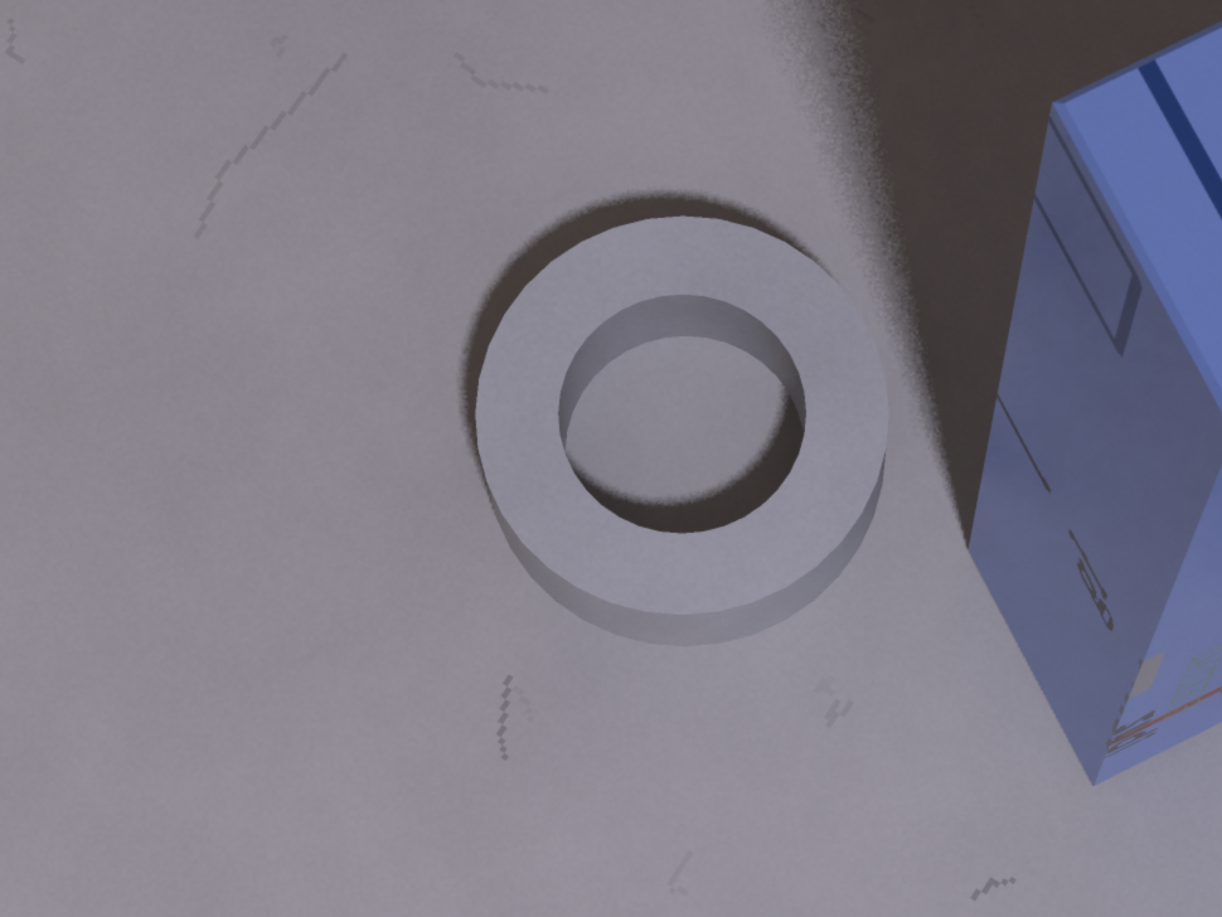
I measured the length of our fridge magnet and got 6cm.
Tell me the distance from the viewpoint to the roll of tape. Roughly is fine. ~55cm.
